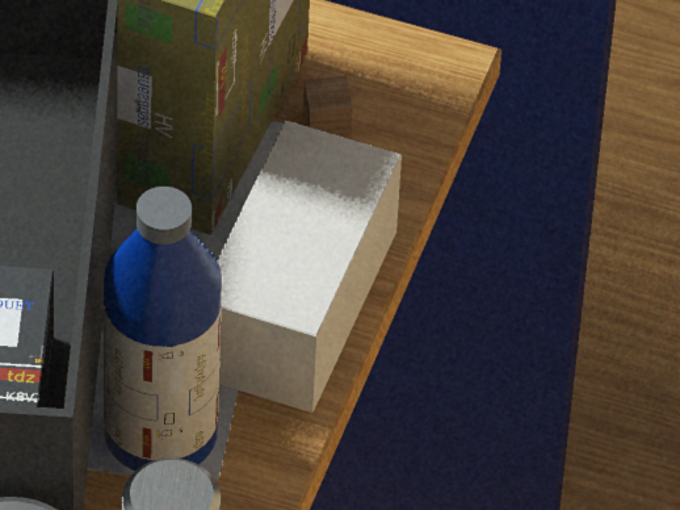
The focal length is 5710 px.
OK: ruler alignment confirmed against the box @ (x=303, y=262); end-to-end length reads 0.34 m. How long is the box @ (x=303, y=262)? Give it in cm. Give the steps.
Actual size ≈ 34.0 cm (given)
So the length is 34.0 cm.
